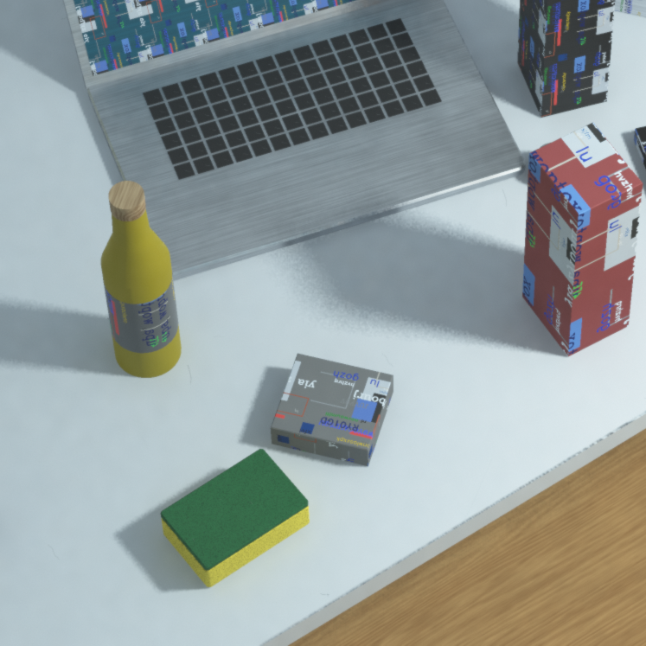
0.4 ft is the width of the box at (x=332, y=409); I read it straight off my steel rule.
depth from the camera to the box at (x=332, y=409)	11.1 ft
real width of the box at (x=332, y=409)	0.4 ft
